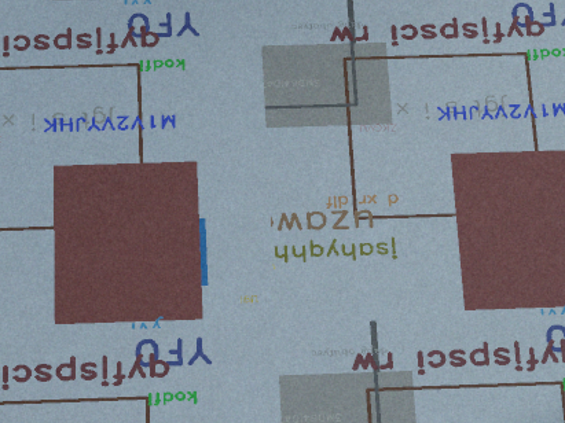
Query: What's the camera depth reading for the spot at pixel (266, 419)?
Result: 545 mm.
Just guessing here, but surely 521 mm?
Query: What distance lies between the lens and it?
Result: 545 mm.
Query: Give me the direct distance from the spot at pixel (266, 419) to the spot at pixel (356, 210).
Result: 47 mm.
